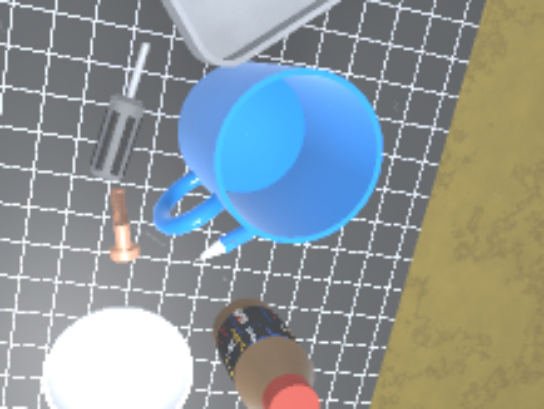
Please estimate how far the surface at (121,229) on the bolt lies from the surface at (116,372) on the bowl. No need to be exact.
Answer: 11 cm
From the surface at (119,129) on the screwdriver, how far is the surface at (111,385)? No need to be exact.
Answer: 18 cm
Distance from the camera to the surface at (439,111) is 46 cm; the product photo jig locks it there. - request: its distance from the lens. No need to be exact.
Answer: 46 cm
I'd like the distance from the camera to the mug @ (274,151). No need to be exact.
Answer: 43 cm
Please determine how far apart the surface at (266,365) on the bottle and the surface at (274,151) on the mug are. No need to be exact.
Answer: 14 cm
